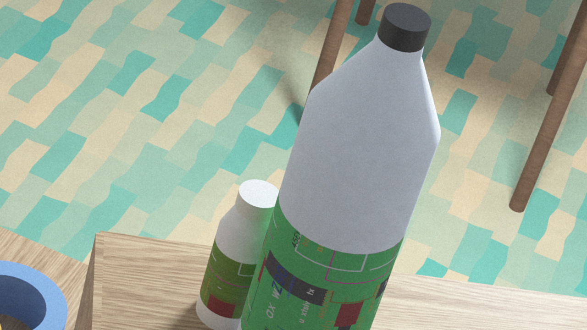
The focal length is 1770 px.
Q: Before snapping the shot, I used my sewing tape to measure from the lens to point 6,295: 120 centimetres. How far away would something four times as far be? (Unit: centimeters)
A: It works out to 480 centimeters.
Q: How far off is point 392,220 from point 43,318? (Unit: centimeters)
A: 40.2 centimeters
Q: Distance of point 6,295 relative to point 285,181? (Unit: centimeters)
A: I get 39 centimeters.
